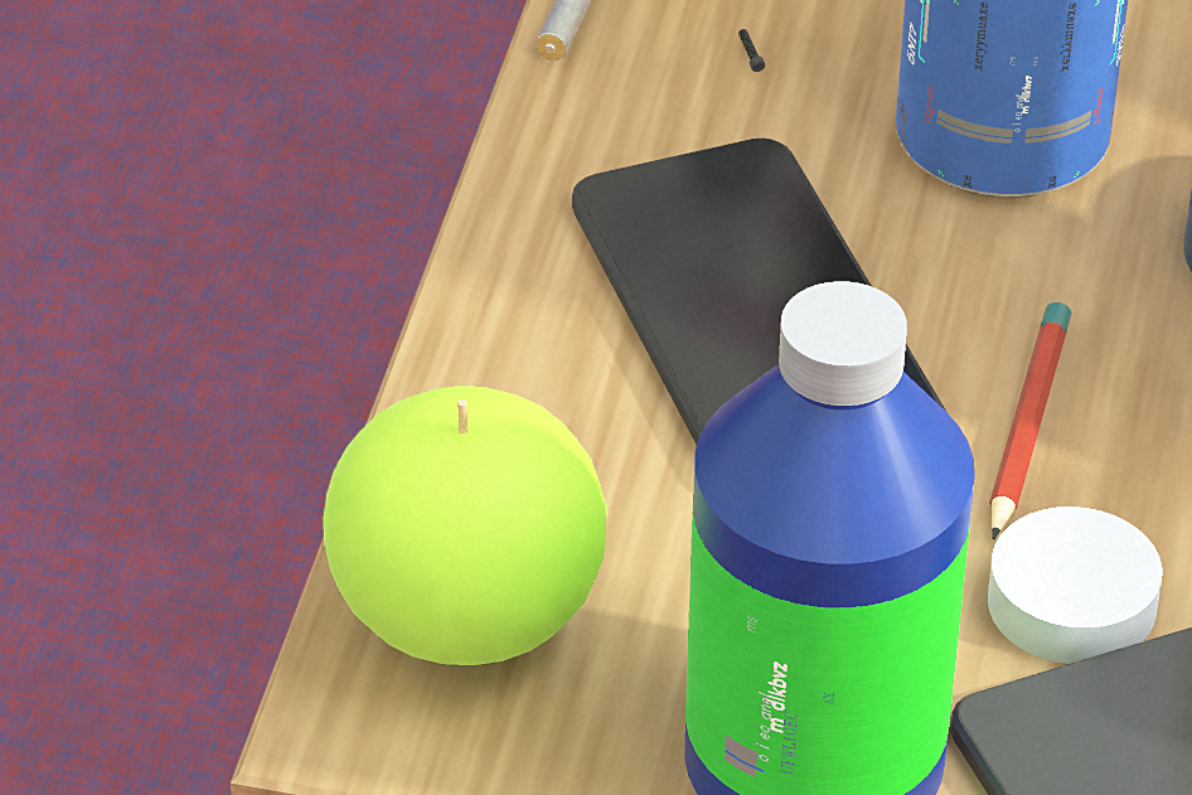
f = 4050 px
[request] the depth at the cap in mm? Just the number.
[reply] 1098
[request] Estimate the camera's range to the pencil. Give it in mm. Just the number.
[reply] 1155
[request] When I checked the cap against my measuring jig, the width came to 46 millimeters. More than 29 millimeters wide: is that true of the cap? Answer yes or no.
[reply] yes
